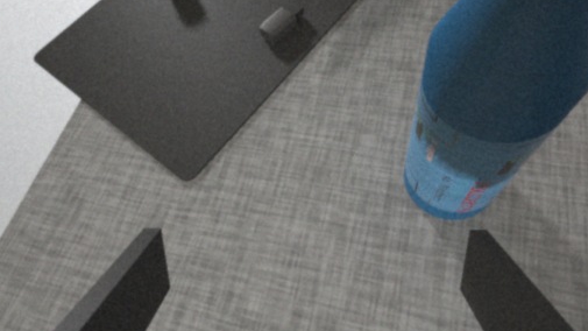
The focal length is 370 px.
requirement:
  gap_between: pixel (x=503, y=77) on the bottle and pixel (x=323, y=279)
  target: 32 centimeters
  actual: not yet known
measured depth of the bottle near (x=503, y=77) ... 10.5 centimeters.
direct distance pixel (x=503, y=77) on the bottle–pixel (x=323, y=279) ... 14.7 centimeters.
